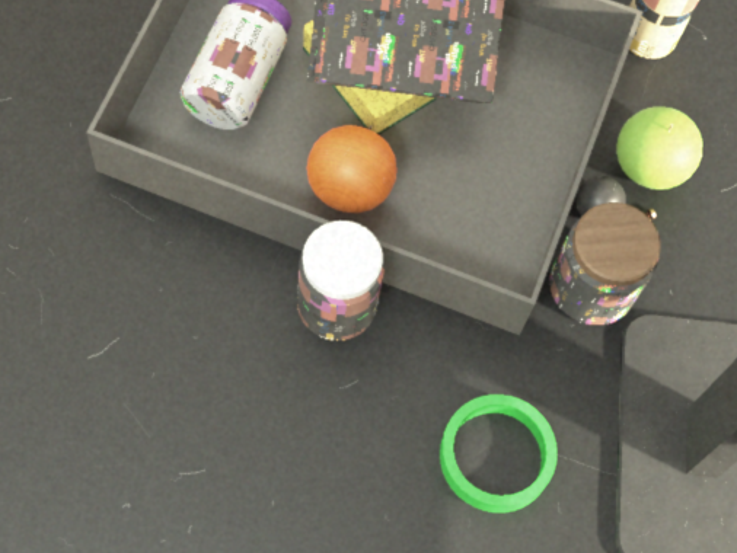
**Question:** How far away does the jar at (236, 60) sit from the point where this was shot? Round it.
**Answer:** About 123 cm

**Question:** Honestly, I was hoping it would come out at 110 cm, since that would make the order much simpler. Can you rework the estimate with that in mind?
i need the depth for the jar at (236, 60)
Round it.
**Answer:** About 123 cm

